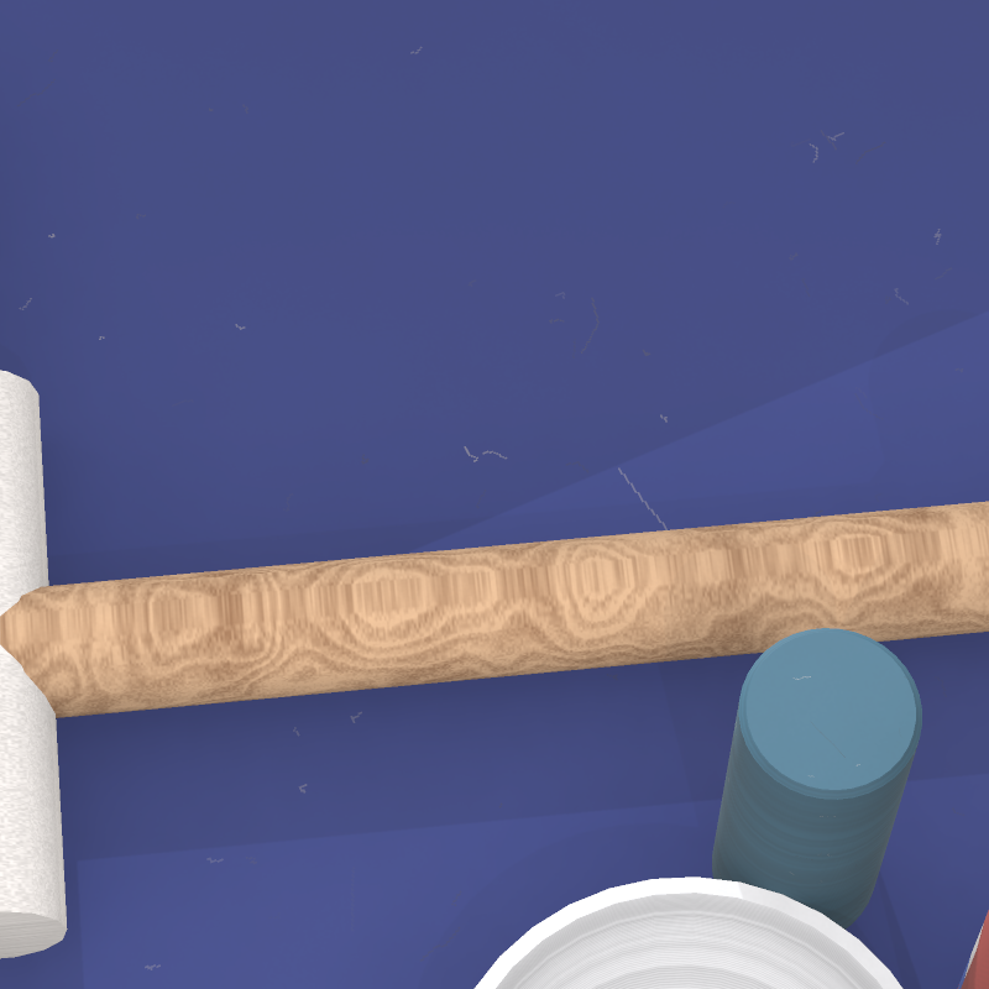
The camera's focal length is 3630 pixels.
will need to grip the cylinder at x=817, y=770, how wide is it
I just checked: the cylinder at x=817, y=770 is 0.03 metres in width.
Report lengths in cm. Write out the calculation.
Actual size ≈ 3.0 cm (your figure)
No estimate is needed, so the answer is 3.0 cm.
